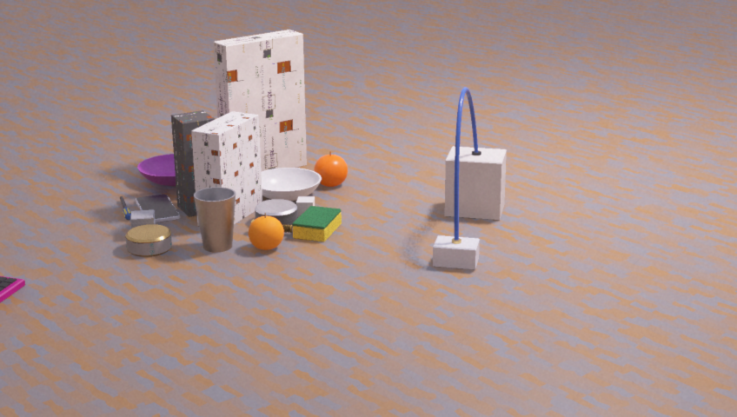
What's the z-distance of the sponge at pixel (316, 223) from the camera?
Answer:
approx. 2.24 m
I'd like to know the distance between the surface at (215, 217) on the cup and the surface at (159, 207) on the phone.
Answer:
approx. 0.28 m
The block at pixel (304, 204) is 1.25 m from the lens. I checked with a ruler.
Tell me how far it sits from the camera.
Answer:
1.25 m
